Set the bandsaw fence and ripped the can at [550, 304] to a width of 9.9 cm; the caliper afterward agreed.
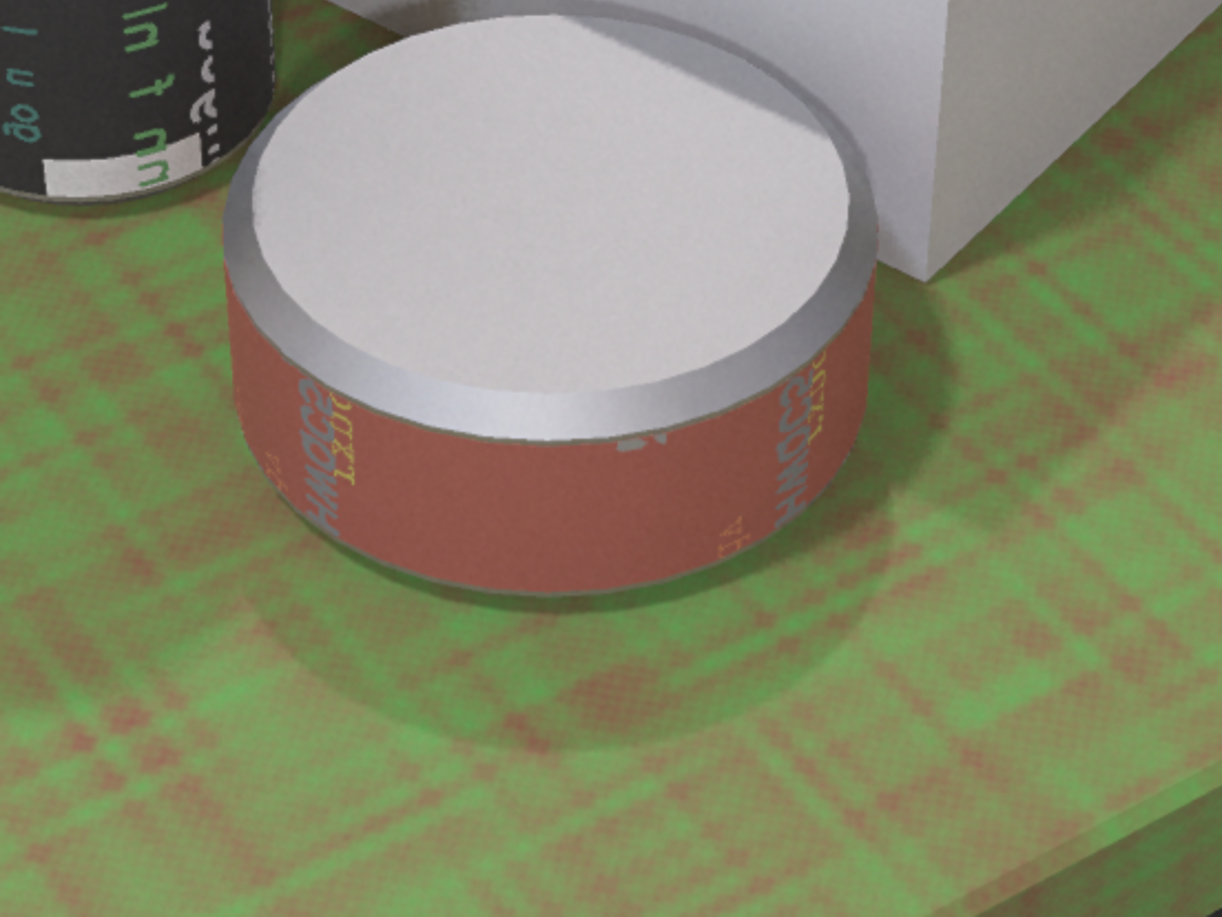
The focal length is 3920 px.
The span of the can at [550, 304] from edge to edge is 9.9 cm.
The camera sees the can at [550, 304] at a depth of 59.1 cm.
